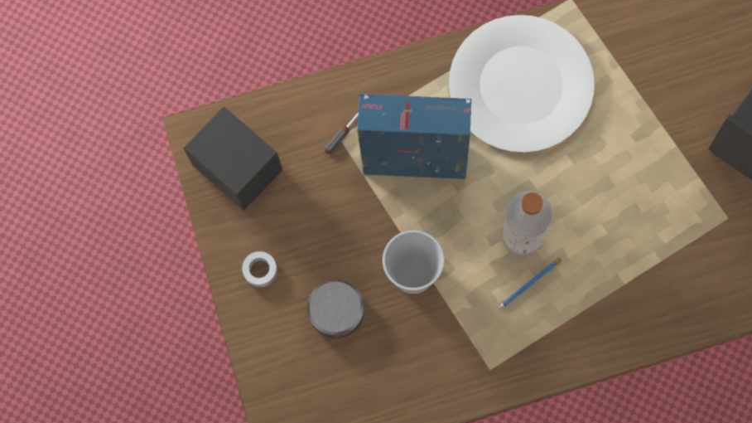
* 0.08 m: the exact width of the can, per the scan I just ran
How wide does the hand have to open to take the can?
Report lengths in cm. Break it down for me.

Real span ~ 8.0 cm, as given
So the width is 8.0 cm.
